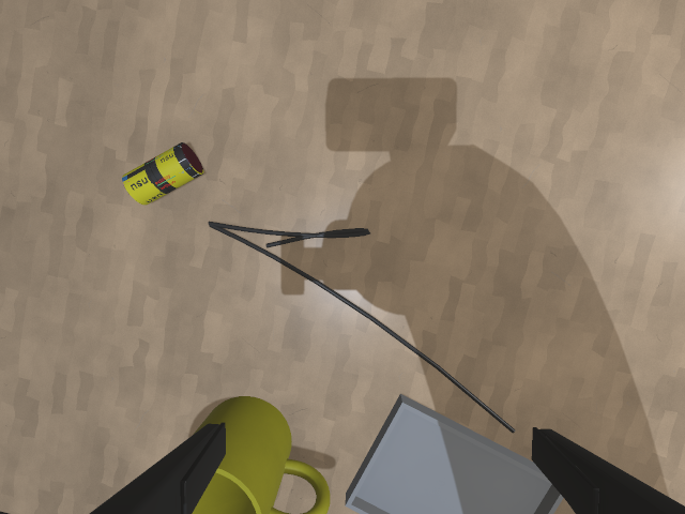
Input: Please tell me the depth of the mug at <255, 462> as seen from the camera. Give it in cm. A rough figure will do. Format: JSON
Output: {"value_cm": 23}
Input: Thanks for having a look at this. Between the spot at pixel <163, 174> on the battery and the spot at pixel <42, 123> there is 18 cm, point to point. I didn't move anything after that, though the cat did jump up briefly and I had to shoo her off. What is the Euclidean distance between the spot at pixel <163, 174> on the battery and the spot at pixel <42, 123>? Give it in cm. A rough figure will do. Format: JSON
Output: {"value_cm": 18}
